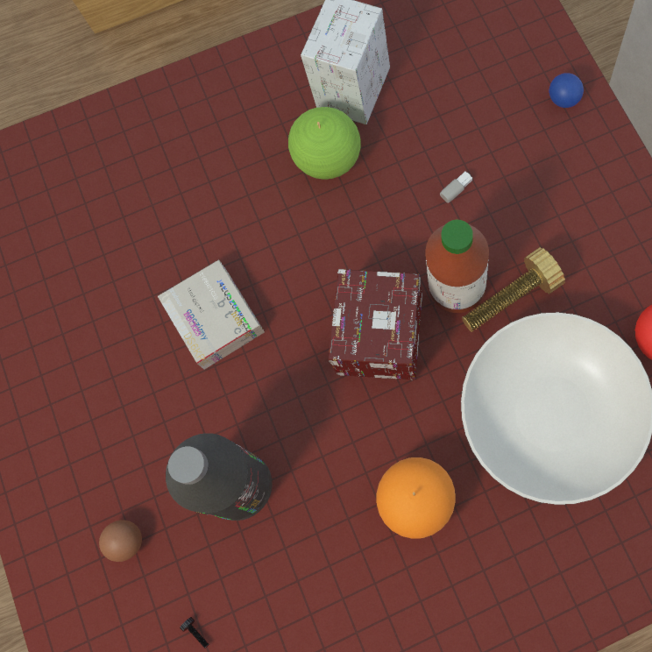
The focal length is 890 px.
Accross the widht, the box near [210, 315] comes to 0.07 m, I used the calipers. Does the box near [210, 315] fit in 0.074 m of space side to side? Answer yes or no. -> Yes
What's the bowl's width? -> 0.18 m
